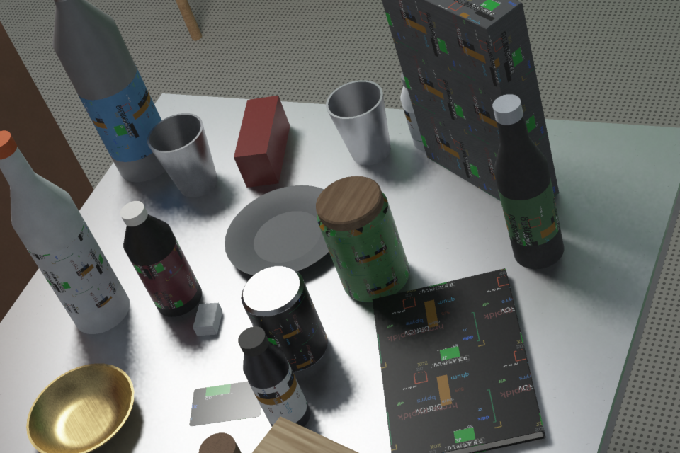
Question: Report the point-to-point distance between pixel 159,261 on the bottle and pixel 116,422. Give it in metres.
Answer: ~0.2 m

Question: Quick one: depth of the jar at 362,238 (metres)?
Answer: Close to 1.39 m.

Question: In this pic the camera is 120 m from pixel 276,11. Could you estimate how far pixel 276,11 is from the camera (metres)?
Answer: That 120 m doesn't fit this picture. I'd estimate 3.19 m.

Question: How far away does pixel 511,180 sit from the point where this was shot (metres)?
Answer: Approximately 1.35 m.

